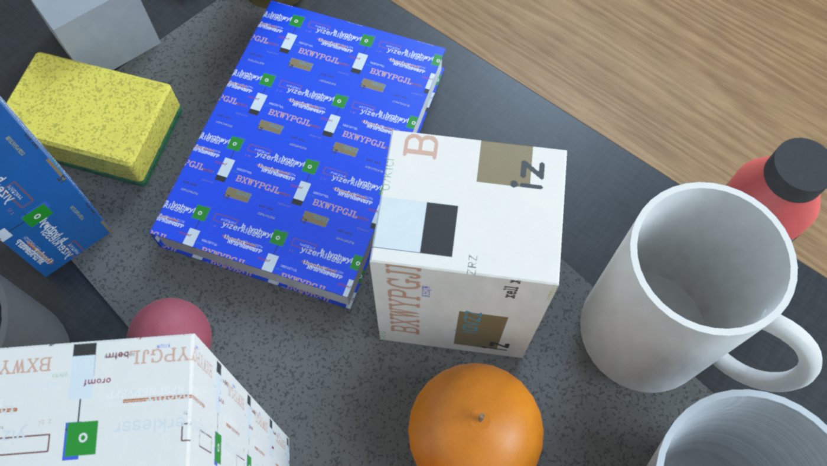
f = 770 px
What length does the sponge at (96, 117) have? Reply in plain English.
10 centimeters, roughly.
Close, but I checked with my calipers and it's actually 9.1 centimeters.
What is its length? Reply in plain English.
According to the information above, 9.1 centimeters.
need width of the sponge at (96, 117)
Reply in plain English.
6.1 centimeters wide.
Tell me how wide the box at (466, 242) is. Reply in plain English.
7.5 centimeters wide.
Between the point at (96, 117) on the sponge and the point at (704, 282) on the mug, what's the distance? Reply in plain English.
Straight line: 34.5 centimeters.
